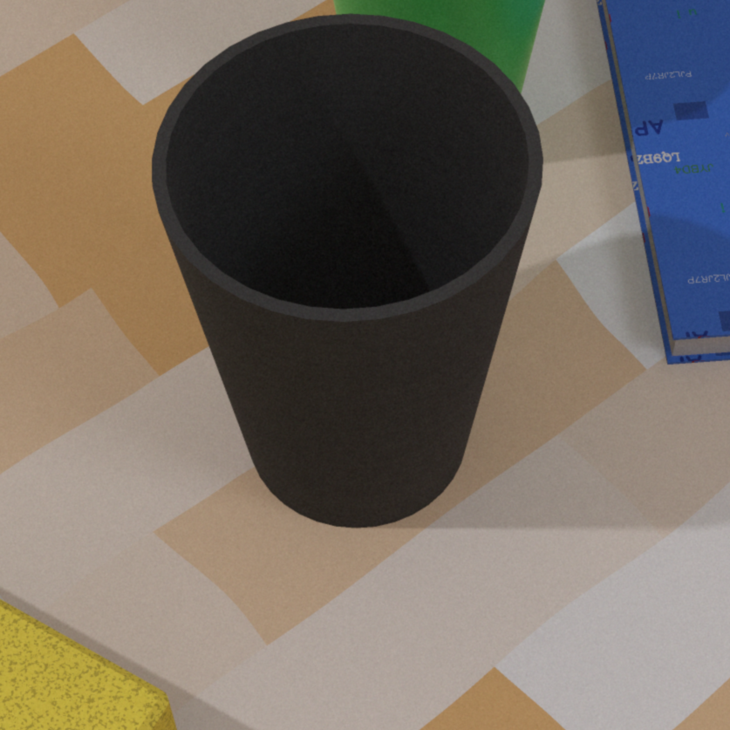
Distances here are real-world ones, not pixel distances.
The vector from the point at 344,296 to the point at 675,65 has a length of 12.8 centimetres.
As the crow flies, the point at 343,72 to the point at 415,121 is 2.1 centimetres.
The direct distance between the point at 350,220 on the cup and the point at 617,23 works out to 13.1 centimetres.
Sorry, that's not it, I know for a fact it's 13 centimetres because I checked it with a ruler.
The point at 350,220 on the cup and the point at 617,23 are 13 centimetres apart.
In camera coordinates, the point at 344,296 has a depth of 46.9 centimetres.
